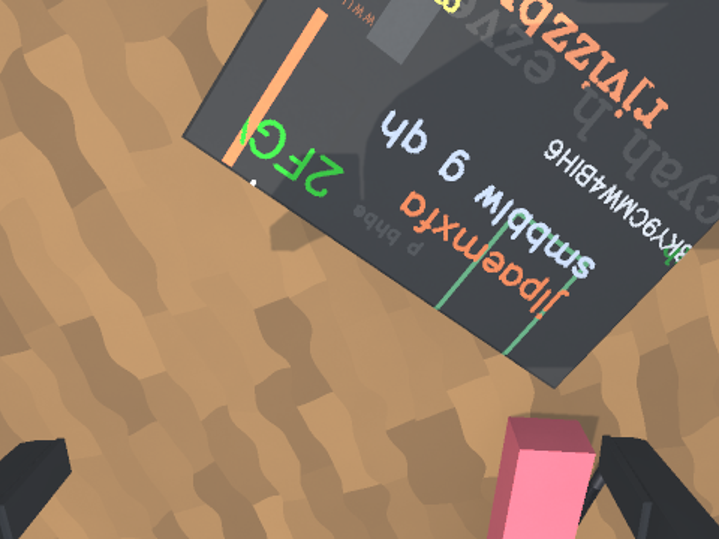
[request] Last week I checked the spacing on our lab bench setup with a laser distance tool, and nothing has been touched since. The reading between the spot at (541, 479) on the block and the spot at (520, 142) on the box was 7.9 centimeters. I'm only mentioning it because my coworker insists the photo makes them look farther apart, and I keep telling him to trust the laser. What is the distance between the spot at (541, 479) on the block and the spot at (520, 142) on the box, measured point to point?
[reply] It's 7.9 centimeters, as stated.
